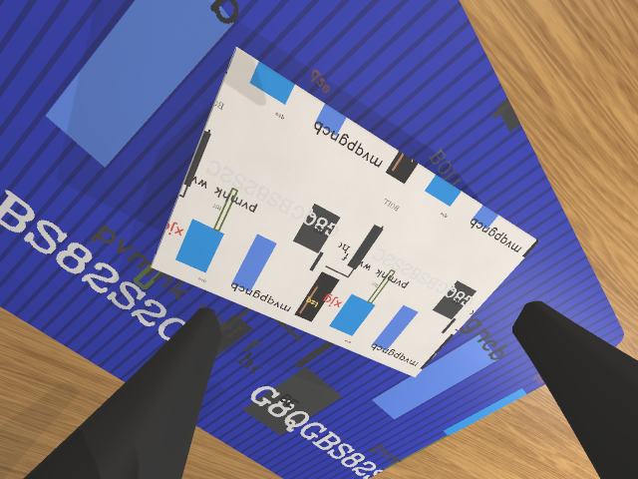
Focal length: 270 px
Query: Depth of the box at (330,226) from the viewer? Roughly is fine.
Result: 14 cm.
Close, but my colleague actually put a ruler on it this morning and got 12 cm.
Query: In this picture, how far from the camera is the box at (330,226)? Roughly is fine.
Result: 12 cm.
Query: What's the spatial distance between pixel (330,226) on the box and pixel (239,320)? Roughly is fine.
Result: 10 cm.
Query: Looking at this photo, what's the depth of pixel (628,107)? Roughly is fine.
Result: 14 cm.
